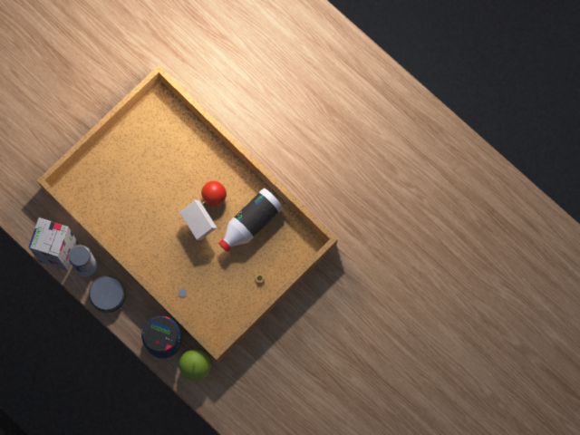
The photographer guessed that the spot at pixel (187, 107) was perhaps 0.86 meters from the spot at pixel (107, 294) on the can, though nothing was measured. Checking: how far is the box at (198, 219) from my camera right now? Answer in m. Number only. 3.75
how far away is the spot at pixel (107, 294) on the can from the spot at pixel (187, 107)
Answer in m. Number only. 0.5
